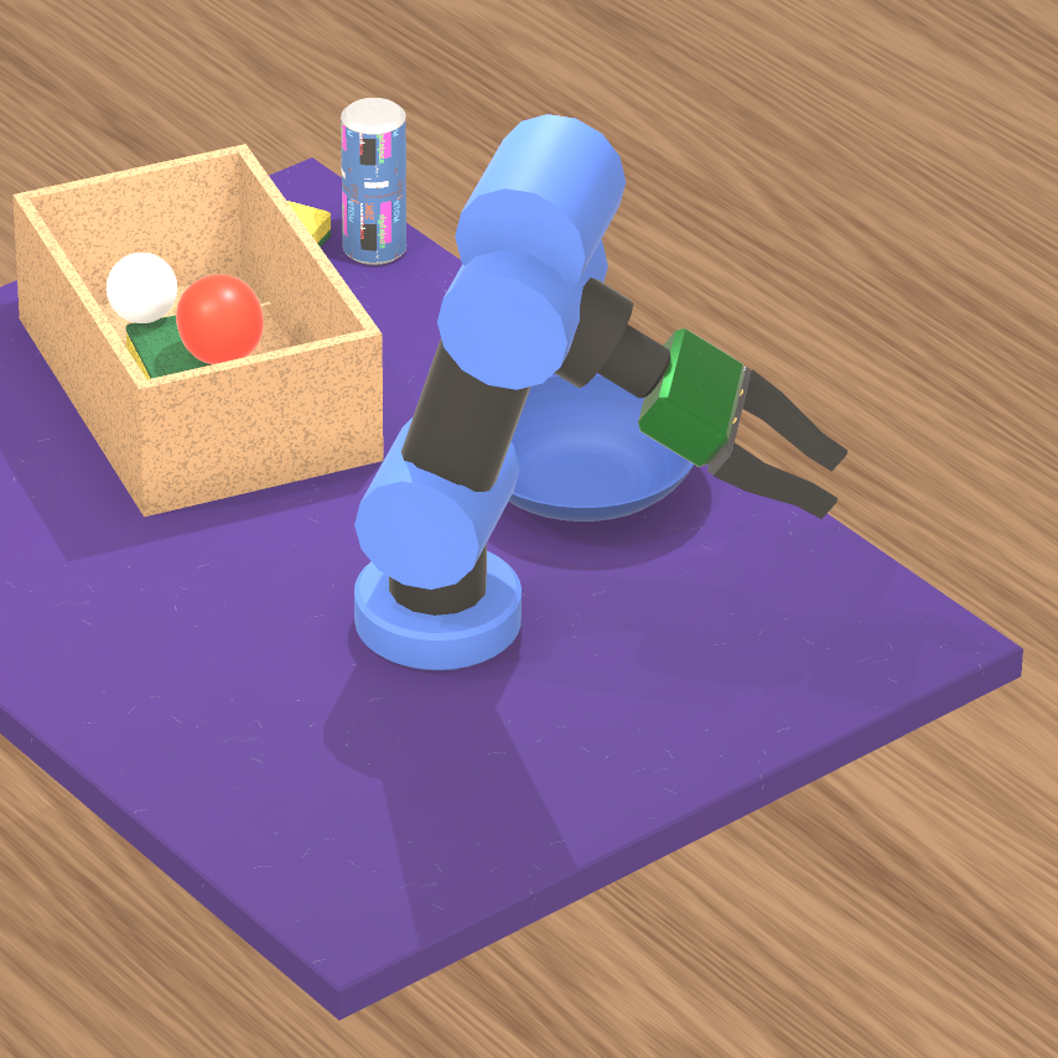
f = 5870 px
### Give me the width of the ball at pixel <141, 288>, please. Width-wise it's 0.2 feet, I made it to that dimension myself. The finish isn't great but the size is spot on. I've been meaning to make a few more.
0.2 feet.

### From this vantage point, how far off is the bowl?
Approximately 16.7 feet.

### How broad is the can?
Approximately 0.2 feet.

